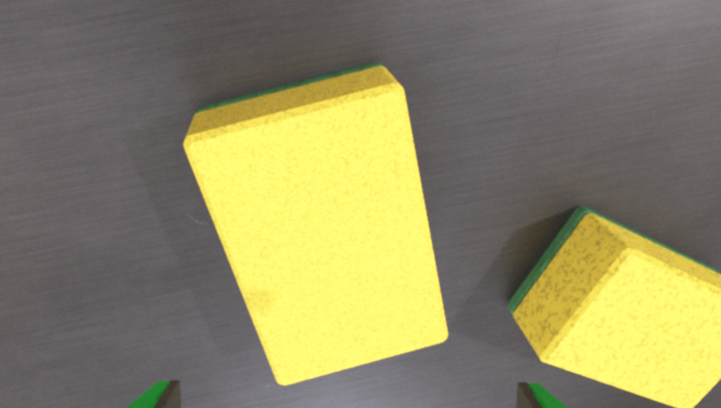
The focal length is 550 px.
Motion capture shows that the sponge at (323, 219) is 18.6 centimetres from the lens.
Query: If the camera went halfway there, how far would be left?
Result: 9.3 centimetres.
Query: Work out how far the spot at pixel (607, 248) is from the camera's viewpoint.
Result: Approx. 21.6 centimetres.
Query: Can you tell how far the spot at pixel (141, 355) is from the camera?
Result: Approx. 24.1 centimetres.
